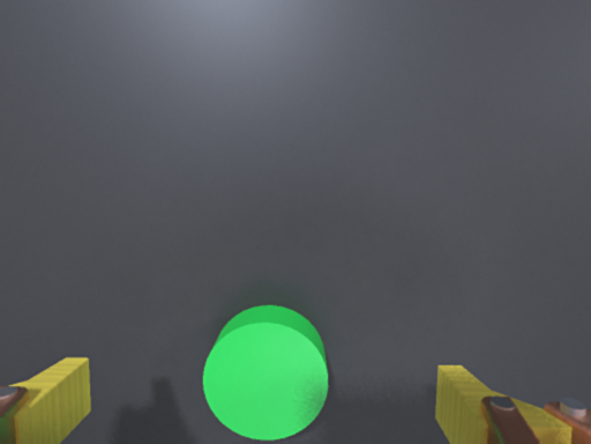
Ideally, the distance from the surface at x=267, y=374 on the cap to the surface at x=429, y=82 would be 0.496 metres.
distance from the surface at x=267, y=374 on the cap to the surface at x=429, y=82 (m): 0.117
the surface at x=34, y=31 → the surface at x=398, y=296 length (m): 0.163
